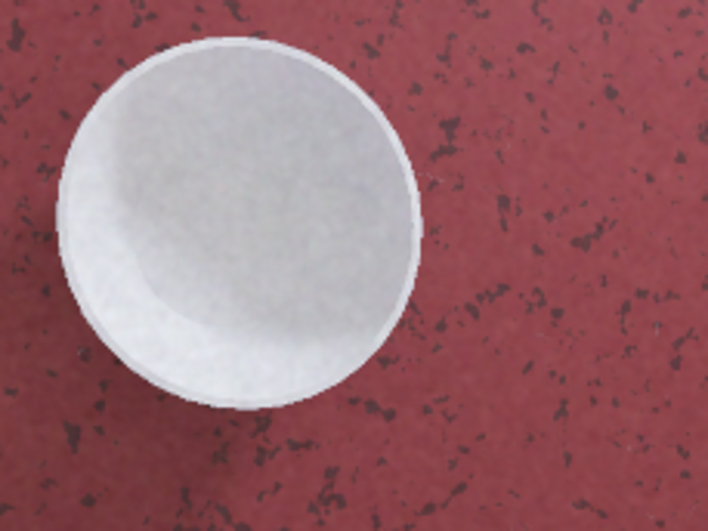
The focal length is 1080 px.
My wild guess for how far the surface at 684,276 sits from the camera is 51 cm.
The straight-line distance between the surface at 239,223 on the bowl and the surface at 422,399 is 10 cm.
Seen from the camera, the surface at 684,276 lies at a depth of 45 cm.
